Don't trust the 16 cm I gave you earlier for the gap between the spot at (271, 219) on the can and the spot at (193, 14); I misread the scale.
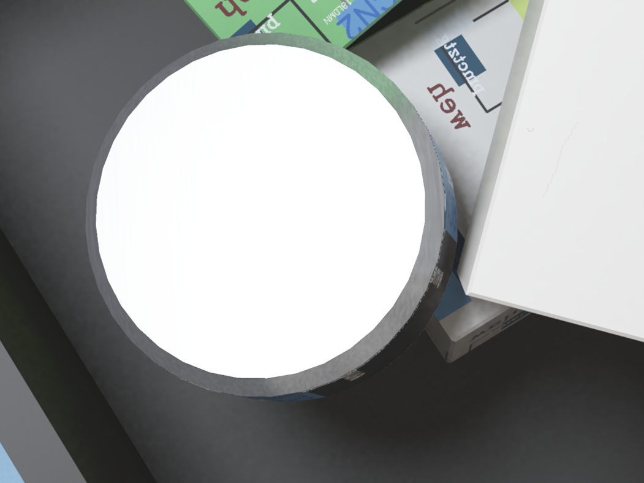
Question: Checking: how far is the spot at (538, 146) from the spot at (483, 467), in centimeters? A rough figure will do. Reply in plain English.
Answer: Straight-line distance, the spot at (538, 146) to the spot at (483, 467): 21 cm.

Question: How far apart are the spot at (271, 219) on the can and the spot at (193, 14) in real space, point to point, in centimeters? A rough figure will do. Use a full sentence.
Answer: The direct distance between the spot at (271, 219) on the can and the spot at (193, 14) works out to 18 cm.

